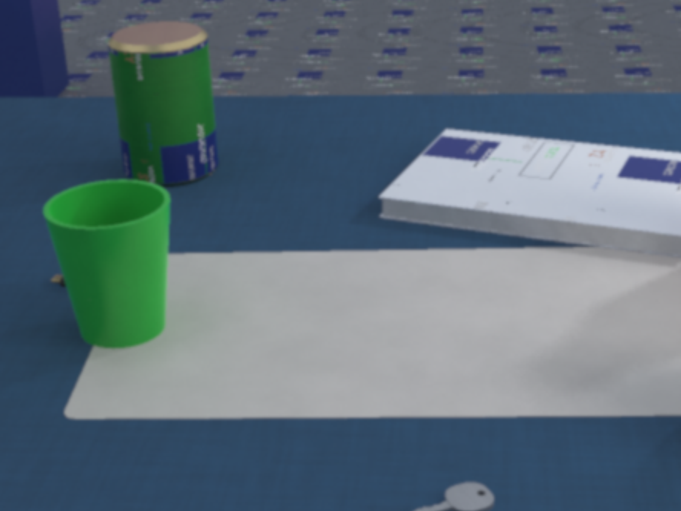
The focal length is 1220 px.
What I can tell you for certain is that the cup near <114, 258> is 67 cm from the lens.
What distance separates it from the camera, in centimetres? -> 67 cm.
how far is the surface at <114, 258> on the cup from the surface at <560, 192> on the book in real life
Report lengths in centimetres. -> About 33.1 cm.
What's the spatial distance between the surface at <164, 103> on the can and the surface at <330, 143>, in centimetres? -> About 16.1 cm.
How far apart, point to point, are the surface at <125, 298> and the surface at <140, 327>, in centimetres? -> About 2.3 cm.
